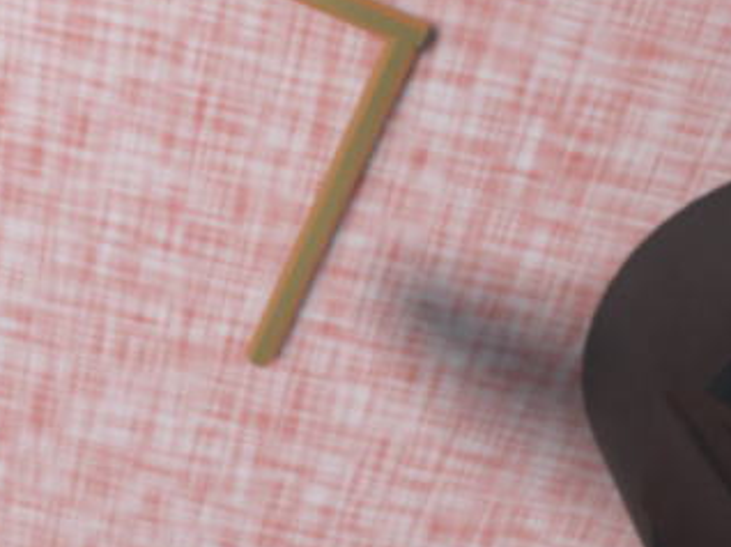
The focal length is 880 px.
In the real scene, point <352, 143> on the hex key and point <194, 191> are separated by 0.036 m, point to point.
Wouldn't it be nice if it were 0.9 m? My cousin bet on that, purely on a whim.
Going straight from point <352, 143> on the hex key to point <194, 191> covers 0.036 m.
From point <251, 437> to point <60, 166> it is 0.077 m.
